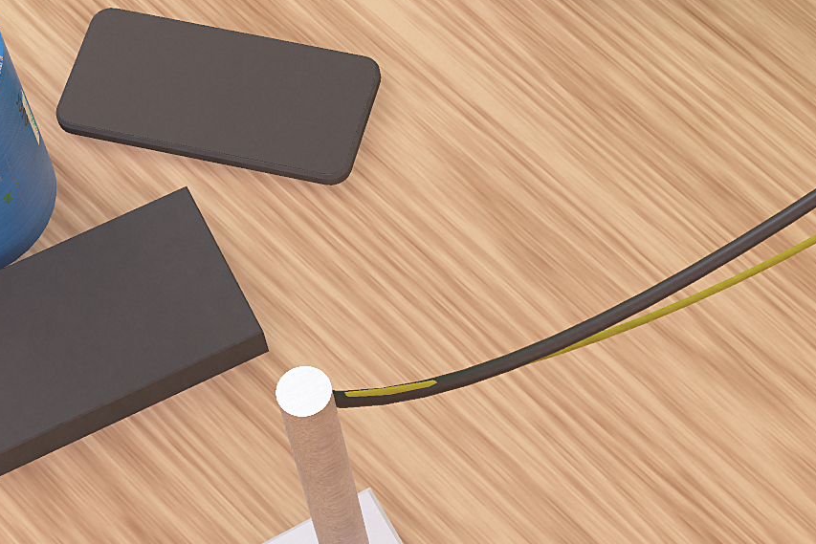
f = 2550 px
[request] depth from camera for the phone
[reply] Approximately 1.182 m.
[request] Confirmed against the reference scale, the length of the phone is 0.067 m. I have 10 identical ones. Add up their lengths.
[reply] 0.67 m.
